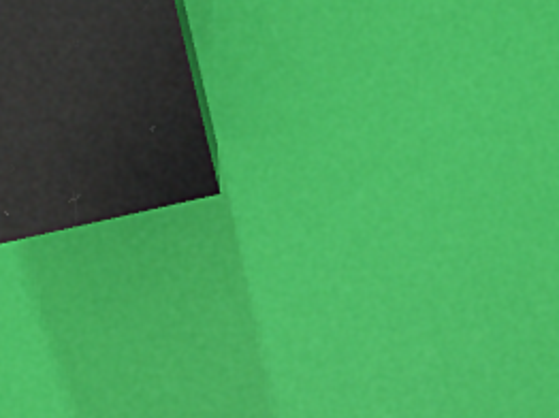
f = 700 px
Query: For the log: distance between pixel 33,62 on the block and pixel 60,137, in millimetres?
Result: 11
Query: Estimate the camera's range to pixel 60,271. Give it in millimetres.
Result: 159
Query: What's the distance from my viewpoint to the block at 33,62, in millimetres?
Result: 103
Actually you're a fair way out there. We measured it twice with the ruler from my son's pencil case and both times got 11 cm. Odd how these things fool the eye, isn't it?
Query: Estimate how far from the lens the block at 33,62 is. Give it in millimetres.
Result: 110
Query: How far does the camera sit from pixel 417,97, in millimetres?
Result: 169
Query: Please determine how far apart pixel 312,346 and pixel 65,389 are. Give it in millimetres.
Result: 67
